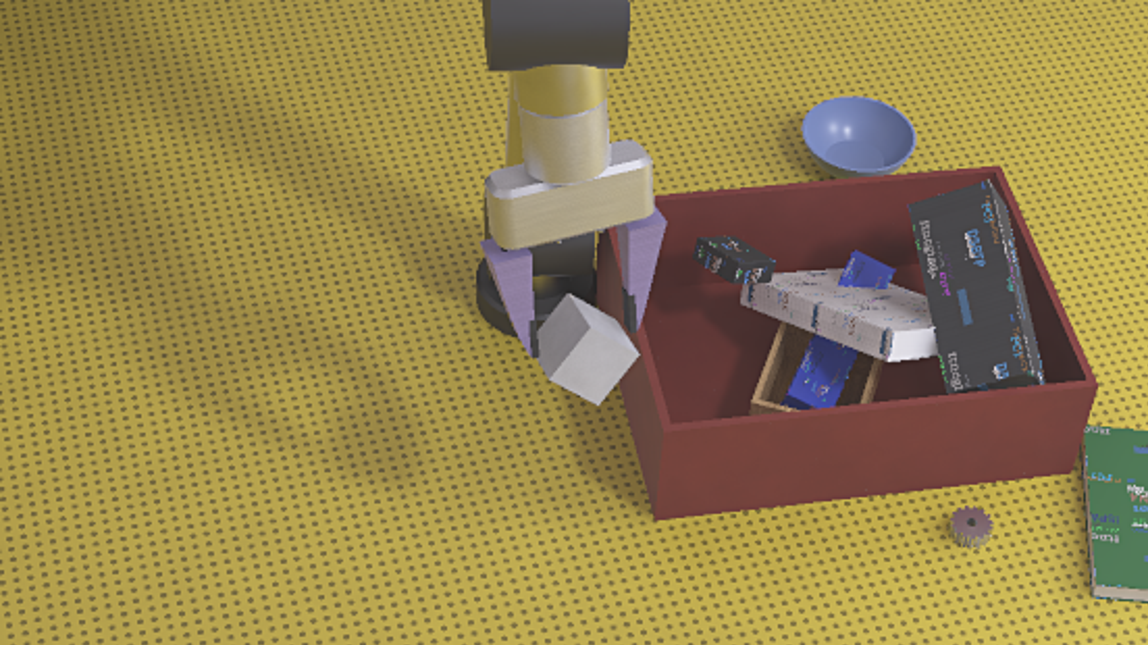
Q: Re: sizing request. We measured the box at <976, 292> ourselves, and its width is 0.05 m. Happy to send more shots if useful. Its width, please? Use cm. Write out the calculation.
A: Physical span ≈ 5.0 cm (as stated)
So the width is 5.0 cm.
